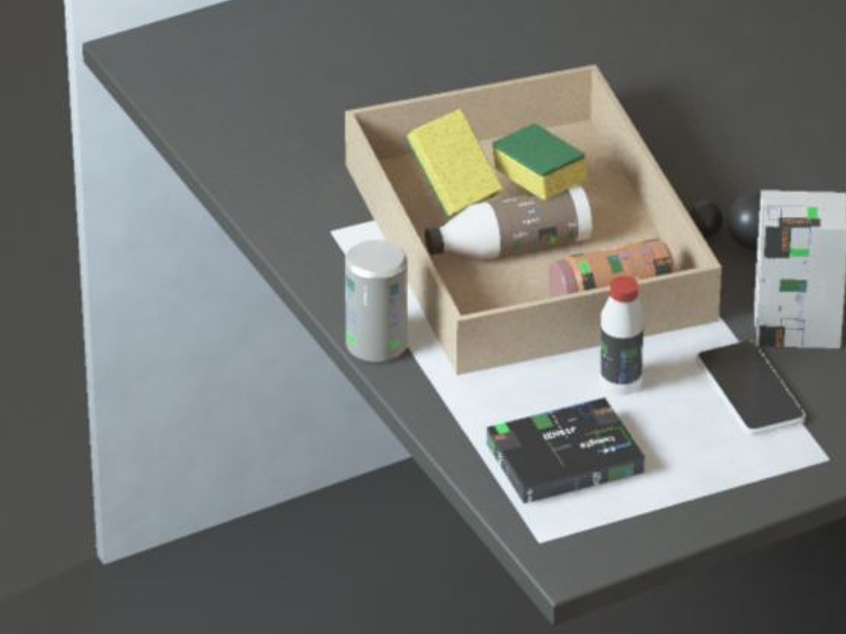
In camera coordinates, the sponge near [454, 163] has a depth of 4.8 meters.
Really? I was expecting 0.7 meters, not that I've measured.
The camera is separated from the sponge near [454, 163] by 4.8 meters.
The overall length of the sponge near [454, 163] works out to 0.1 meters.
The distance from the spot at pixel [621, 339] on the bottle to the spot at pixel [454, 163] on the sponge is 0.3 meters.
